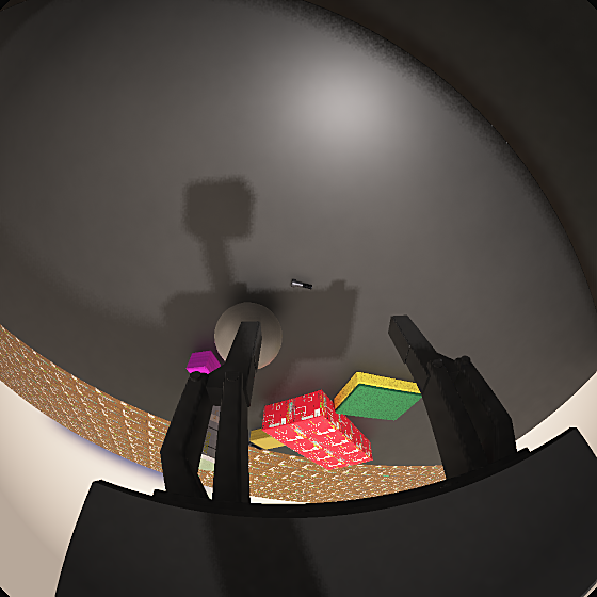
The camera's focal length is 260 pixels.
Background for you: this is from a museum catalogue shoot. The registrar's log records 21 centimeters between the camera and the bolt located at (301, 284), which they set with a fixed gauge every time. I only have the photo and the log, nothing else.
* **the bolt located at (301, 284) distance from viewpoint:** 21 centimeters
